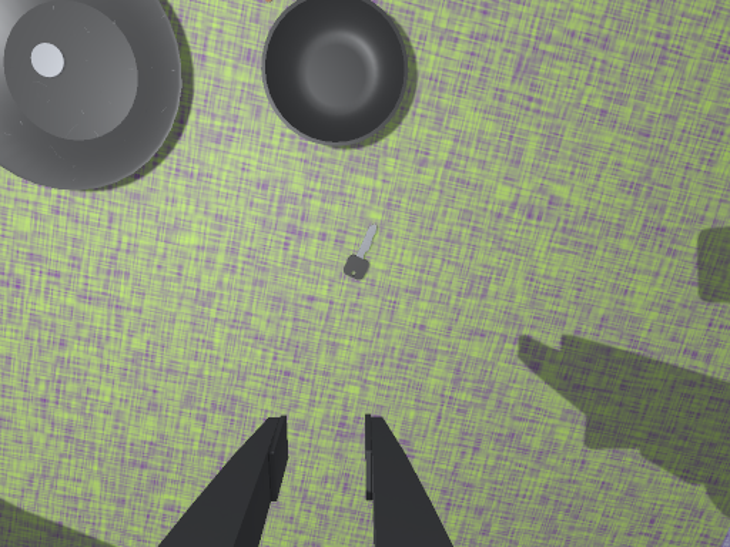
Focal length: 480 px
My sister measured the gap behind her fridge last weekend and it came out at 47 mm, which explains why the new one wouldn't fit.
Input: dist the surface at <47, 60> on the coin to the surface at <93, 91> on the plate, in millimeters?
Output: 40 mm
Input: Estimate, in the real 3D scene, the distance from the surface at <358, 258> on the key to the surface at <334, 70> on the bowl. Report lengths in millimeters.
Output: 157 mm
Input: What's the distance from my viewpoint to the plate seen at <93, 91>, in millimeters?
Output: 388 mm
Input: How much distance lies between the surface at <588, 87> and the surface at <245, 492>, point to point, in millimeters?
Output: 420 mm
